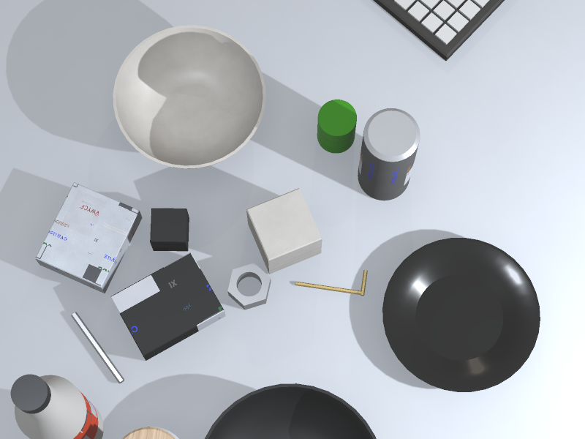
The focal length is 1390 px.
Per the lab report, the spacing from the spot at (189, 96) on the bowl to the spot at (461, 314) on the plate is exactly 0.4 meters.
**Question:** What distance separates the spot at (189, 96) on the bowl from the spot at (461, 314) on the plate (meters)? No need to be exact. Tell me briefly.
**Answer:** You said it's 0.4 meters.

